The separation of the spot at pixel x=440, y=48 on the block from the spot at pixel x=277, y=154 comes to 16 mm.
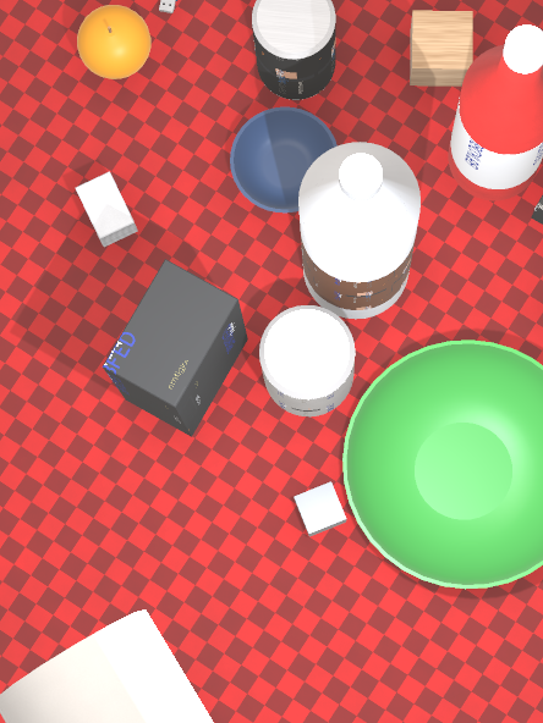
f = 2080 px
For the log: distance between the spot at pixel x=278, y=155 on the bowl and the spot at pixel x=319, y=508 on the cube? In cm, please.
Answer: 30.1 centimeters.
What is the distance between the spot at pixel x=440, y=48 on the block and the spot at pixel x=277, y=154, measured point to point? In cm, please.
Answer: That 16 mm doesn't fit this picture. I'd estimate 16.2 centimeters.
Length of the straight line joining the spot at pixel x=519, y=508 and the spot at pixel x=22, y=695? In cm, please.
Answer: 70.5 centimeters.
